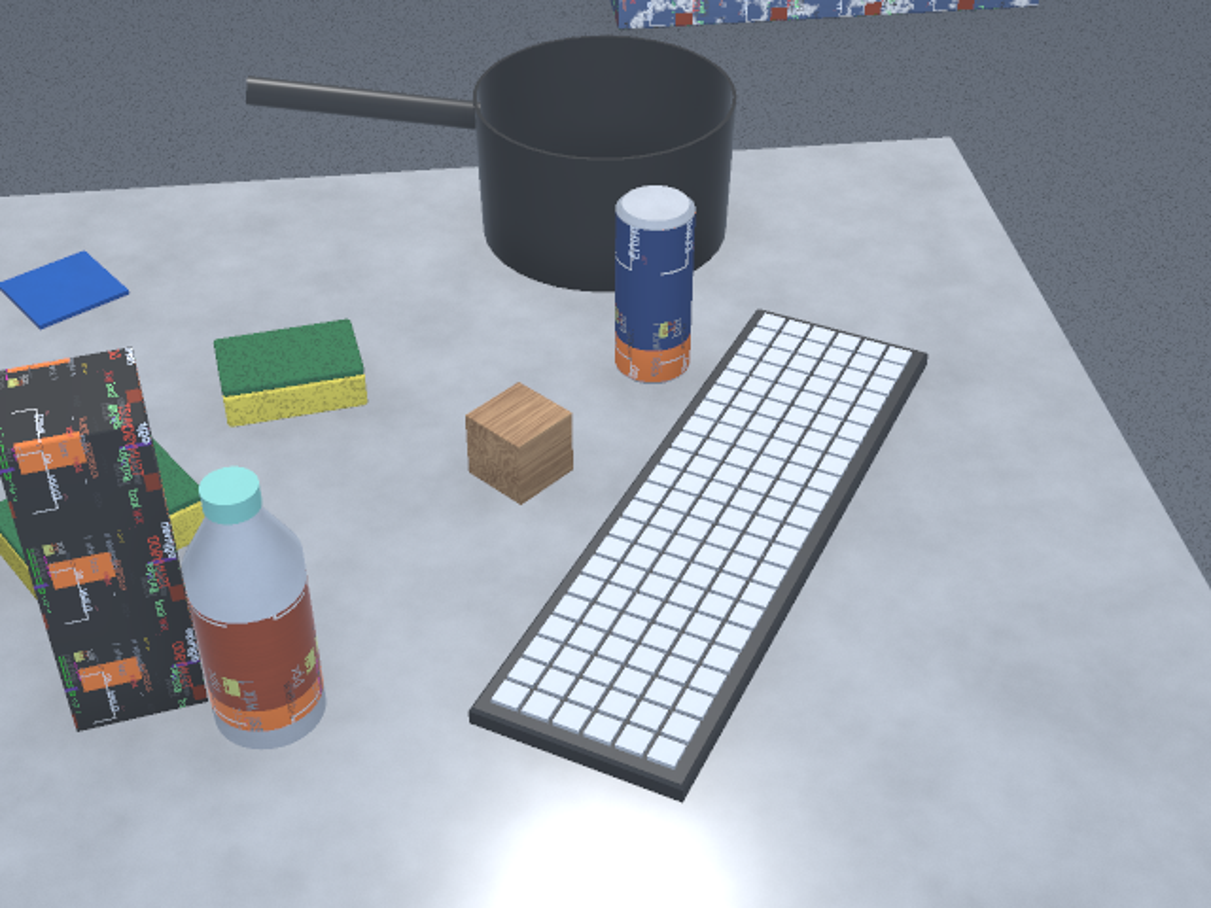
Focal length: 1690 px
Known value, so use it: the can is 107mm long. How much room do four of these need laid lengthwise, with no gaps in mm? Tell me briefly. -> Going by the figure you gave, it's 428mm.
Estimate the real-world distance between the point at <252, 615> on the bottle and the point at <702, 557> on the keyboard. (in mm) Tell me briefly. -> Straight line: 223mm.
